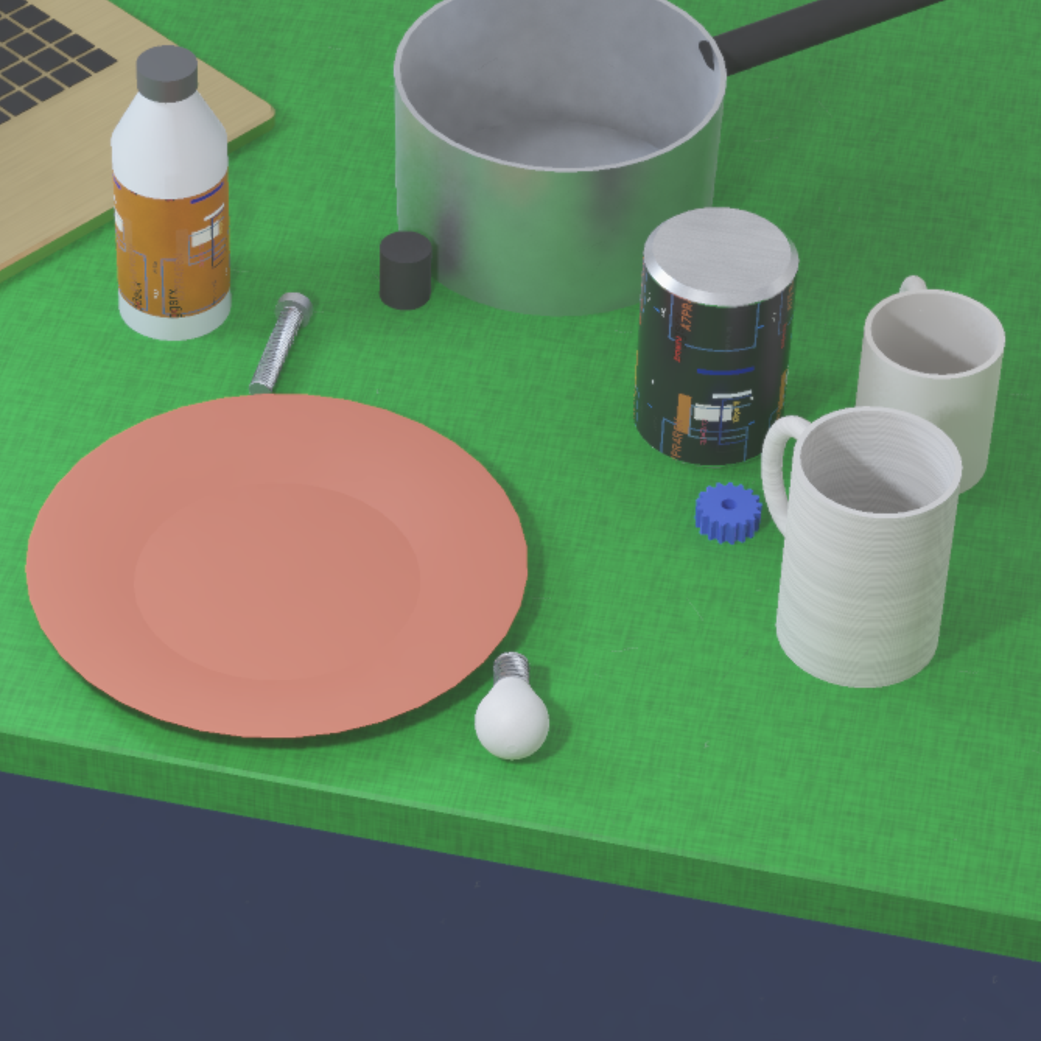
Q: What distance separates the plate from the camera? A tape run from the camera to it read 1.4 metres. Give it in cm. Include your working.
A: Distance from the camera ~ 140.0 cm (given)
Answer: 140.0 cm
